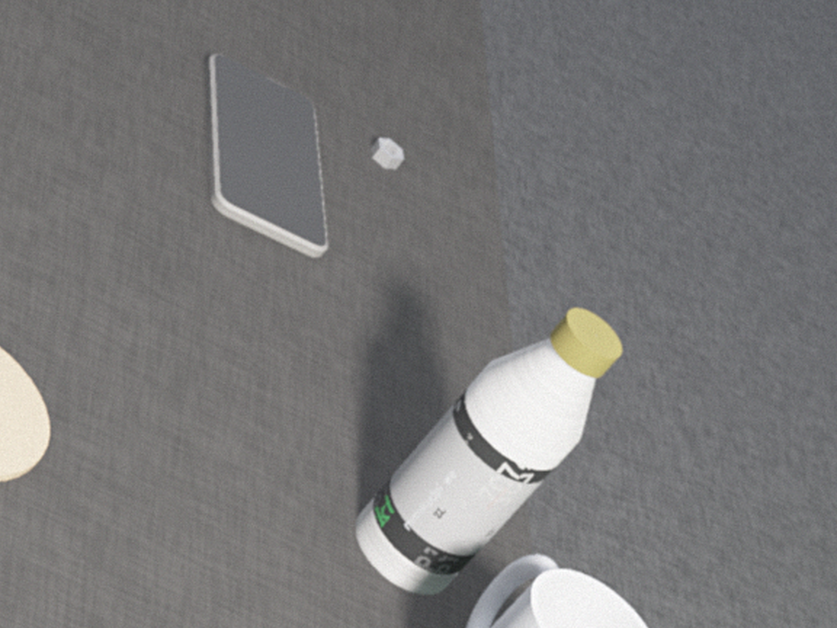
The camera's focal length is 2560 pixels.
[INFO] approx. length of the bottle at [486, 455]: 15.9 centimetres
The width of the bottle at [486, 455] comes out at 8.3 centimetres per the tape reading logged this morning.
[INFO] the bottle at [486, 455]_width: 8.3 centimetres
